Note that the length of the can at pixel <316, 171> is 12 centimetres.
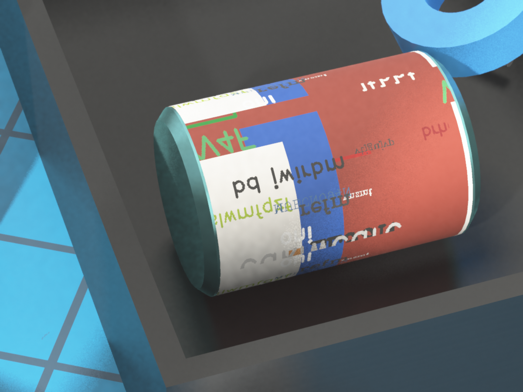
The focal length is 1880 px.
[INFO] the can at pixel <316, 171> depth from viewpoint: 65 centimetres
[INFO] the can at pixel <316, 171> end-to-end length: 12 centimetres
